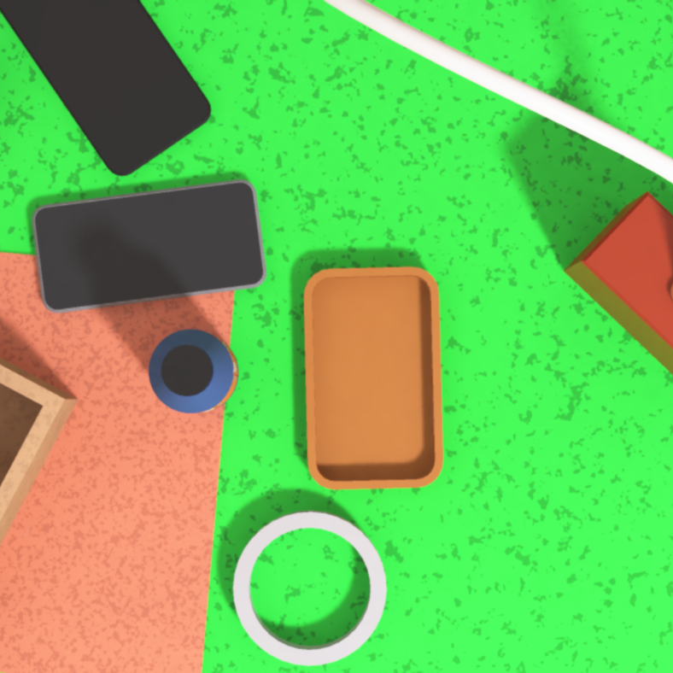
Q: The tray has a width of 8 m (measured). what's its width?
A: That 8 m doesn't fit this picture. I'd estimate 8 cm.
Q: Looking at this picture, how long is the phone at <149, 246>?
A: roughly 14 cm
